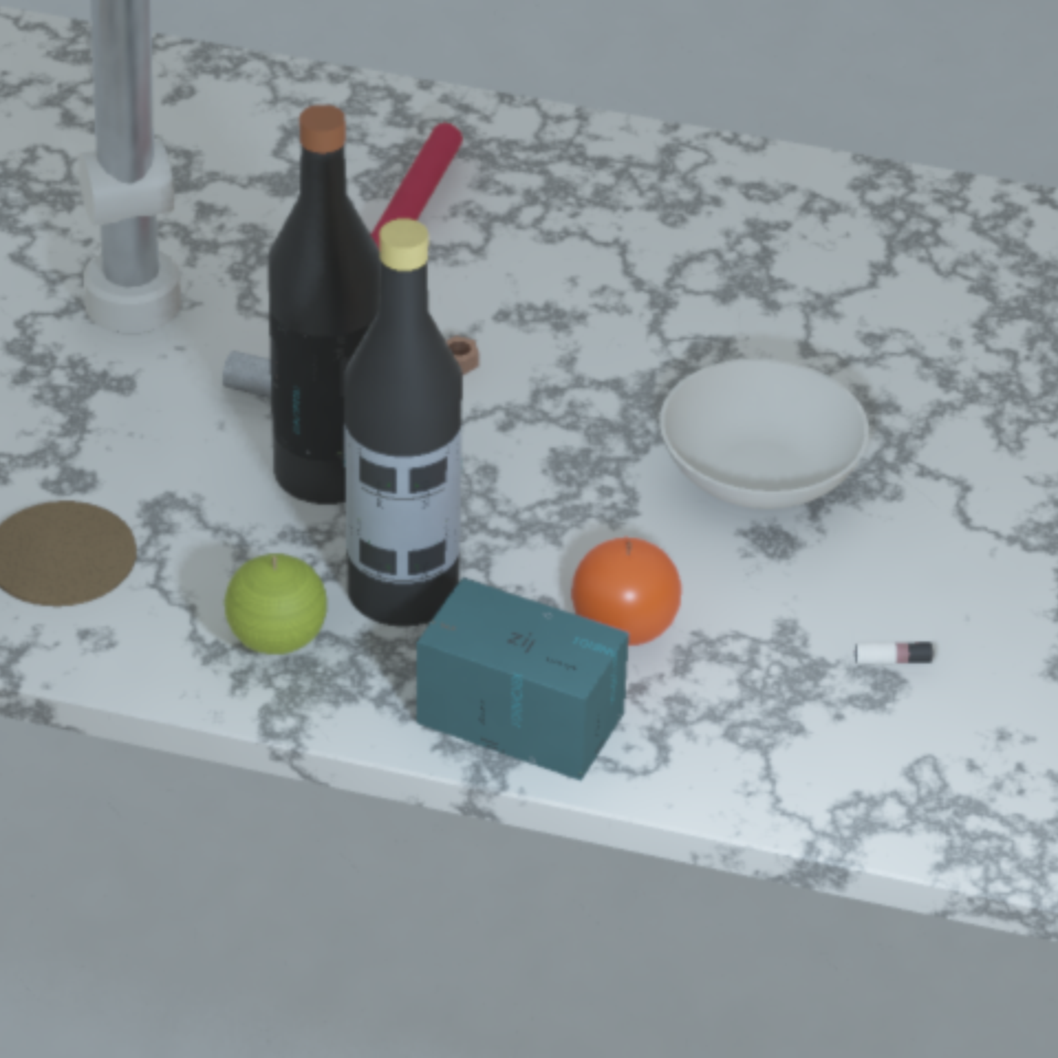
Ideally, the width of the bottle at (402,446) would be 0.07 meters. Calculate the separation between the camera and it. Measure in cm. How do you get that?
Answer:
True span ≈ 7.4 cm
Opposite edges: (347, 422), (461, 422)
Span in the image = 461 - 347 = 114 px
Focal length ≈ 3660 px
Depth = focal length · true span / span in the image = 3660 · 7.4 / 114 = 237.6 cm
